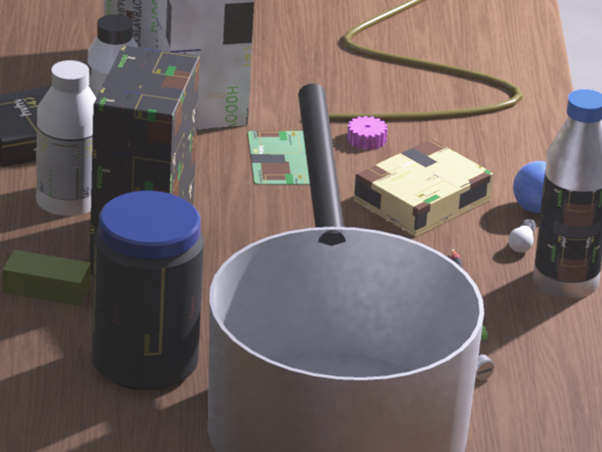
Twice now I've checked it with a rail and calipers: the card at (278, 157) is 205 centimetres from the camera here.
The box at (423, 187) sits 199 centimetres from the camera.
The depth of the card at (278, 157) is 205 centimetres.
